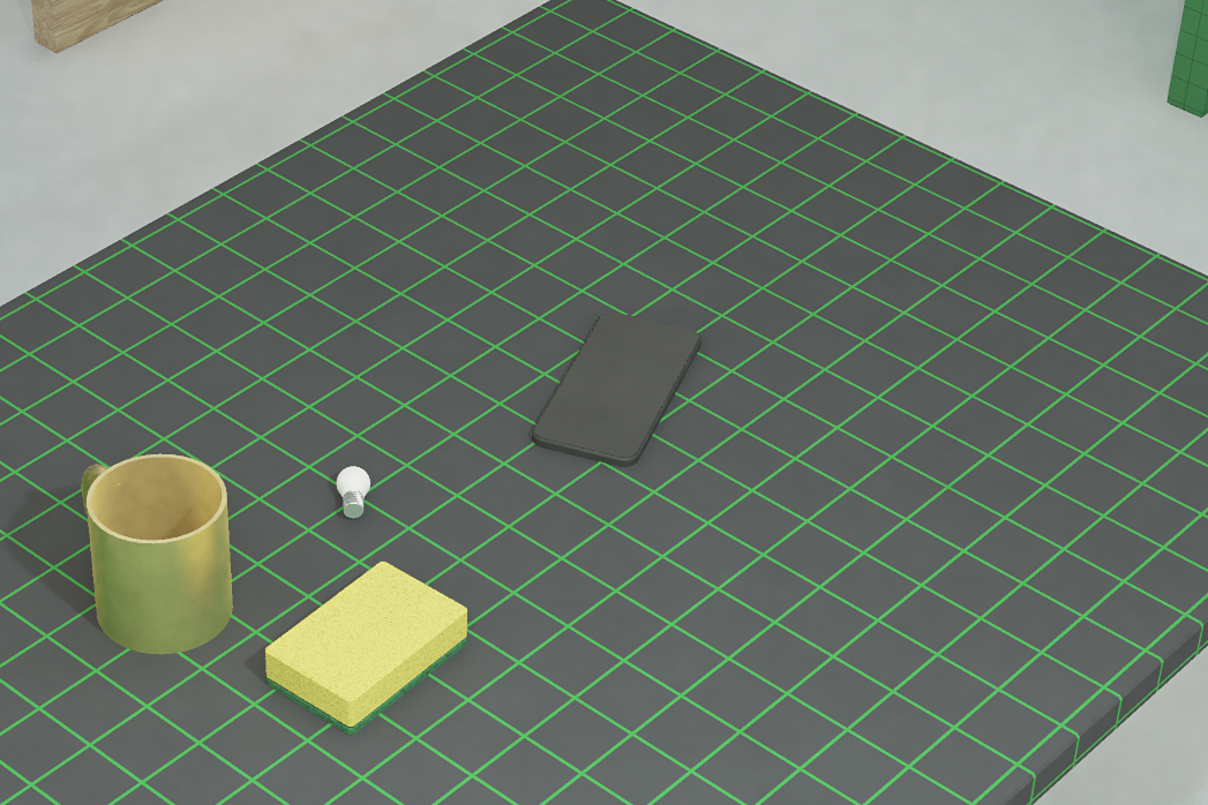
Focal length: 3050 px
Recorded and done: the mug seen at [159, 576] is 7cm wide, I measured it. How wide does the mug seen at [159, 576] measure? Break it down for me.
Actual size = 7.0 cm (as stated)
So the width is 7.0 cm.
